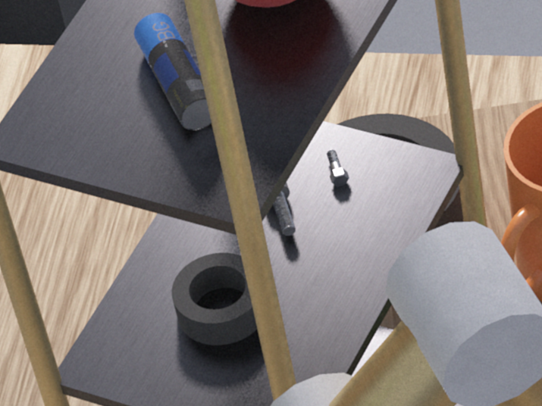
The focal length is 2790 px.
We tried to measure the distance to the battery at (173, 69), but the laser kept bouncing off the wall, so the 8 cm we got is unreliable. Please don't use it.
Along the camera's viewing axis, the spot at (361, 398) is 126 cm out.
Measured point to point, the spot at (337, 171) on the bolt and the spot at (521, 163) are 20 cm apart.
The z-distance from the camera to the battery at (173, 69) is 140 cm.
